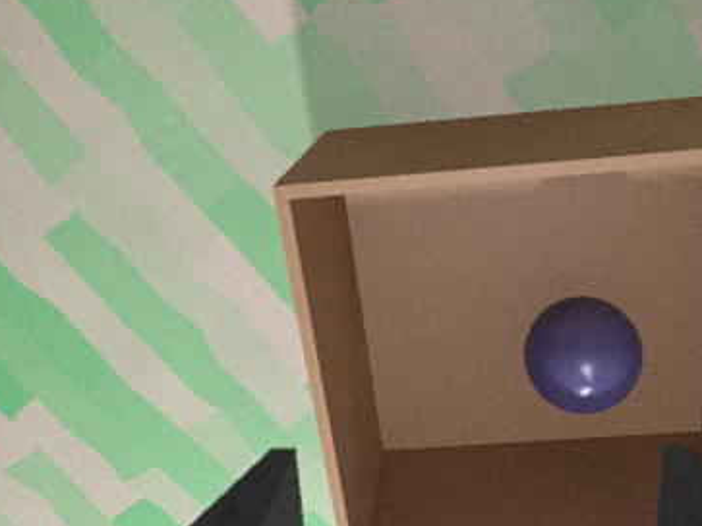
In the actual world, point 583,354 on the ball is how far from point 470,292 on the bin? 0.055 meters
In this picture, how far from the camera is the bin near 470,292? 0.275 meters
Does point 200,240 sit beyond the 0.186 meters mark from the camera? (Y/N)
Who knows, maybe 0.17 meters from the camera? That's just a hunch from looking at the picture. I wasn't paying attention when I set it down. Y
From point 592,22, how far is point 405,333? 0.134 meters
